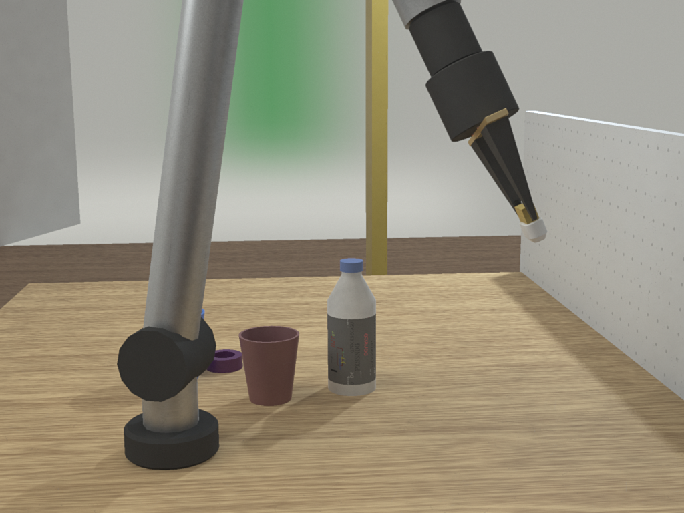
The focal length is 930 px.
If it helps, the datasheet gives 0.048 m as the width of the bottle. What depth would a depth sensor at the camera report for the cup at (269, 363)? 0.894 m
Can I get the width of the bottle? 0.048 m
